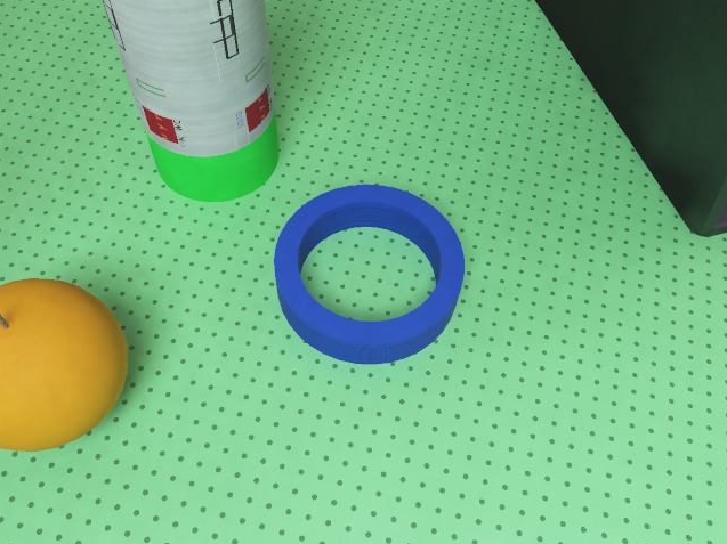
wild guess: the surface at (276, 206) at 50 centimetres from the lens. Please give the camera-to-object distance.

It's 41 centimetres away.

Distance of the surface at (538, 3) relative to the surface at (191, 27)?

They're about 31 centimetres apart.

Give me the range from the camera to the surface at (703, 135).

35.9 centimetres from the camera.

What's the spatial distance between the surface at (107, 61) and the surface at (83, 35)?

3.3 centimetres

